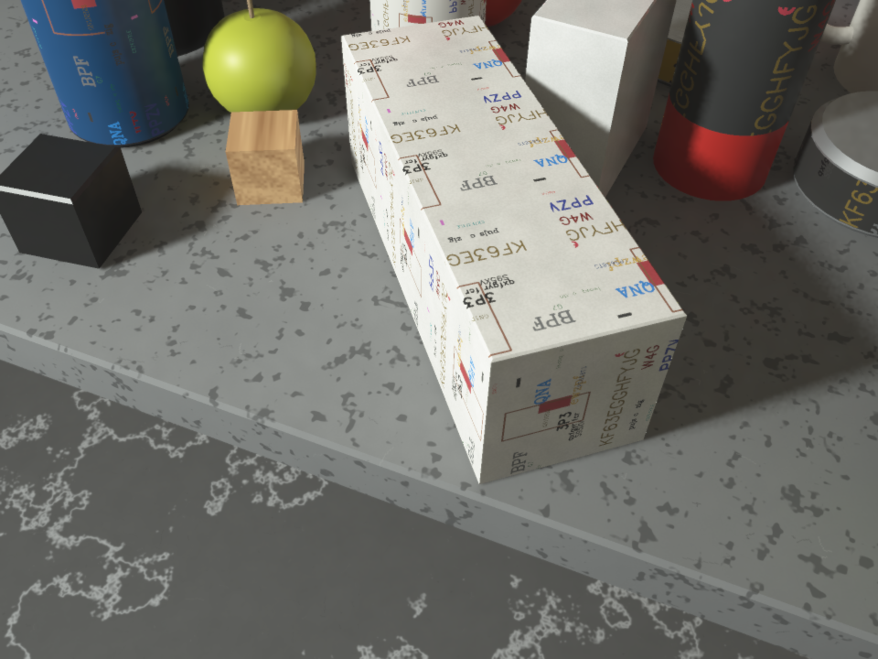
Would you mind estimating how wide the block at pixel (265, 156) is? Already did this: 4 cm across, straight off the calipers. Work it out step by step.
Physical size = 4.0 cm (as stated)
So the width is 4.0 cm.
